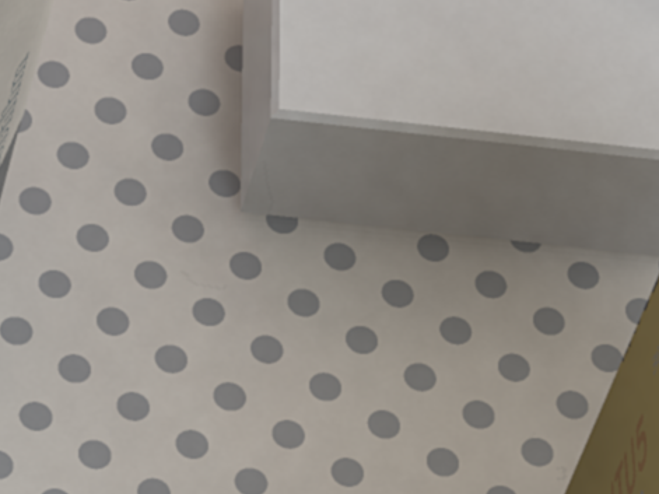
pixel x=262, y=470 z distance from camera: 750 millimetres
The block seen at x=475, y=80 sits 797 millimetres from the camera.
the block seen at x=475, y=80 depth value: 797 millimetres
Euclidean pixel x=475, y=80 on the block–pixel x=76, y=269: 57 millimetres
